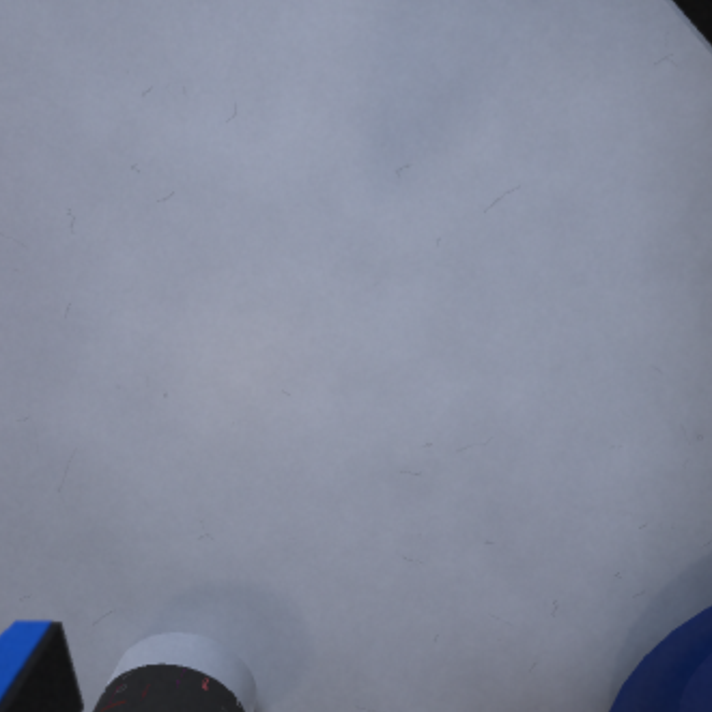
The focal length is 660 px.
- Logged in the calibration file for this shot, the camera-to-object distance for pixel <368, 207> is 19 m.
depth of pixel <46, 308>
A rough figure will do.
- 21cm.
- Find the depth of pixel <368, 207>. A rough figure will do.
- It looks closer to 19cm, so I'd double-check that 19 m.
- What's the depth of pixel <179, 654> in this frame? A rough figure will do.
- 24cm.
